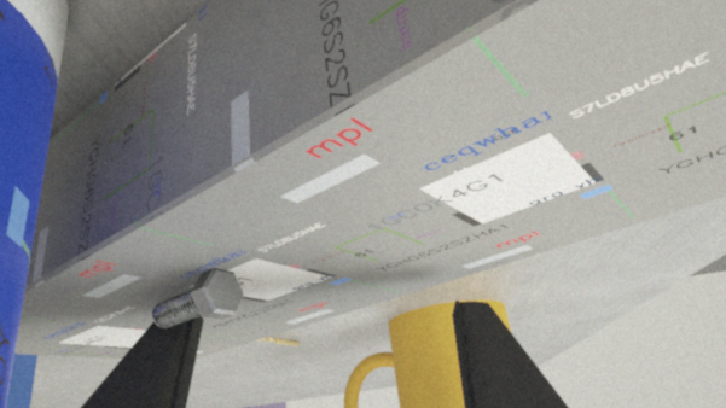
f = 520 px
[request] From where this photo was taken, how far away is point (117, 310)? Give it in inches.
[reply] 5
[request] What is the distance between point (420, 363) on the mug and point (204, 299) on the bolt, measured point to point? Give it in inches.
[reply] 9.3
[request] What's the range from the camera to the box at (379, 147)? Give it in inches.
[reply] 2.8
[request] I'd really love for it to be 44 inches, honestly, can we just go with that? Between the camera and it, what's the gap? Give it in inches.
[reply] 2.8
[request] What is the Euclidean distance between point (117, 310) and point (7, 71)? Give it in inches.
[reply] 3
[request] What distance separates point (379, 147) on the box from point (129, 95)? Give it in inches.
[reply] 2.2
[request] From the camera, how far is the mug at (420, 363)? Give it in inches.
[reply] 12.5
